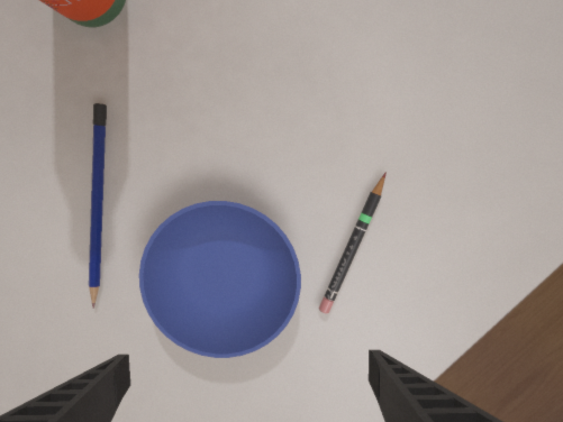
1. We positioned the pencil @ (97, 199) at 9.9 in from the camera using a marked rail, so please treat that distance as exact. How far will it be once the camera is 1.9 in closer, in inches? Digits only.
8
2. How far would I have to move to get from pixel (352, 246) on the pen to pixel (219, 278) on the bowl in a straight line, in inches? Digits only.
3.2
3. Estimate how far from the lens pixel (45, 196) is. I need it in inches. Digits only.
10.2
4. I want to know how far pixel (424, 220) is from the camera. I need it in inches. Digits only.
10.2
